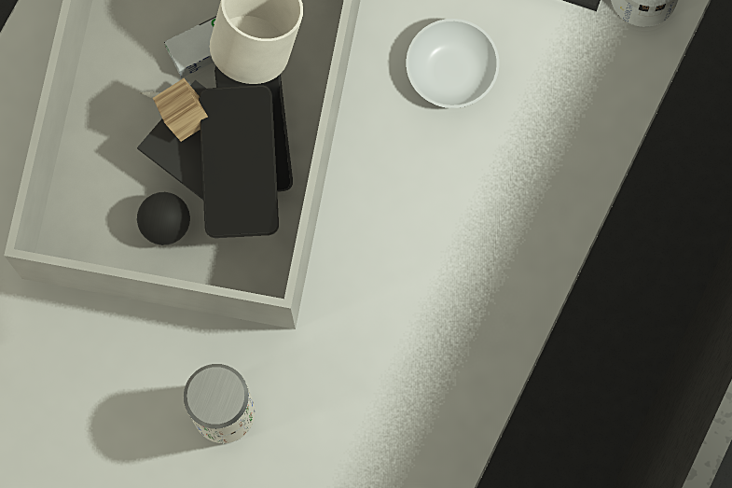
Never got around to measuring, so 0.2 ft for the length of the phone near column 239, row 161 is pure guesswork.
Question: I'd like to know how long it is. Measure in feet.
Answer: 0.5 ft.

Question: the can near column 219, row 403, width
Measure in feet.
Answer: 0.2 ft or so.

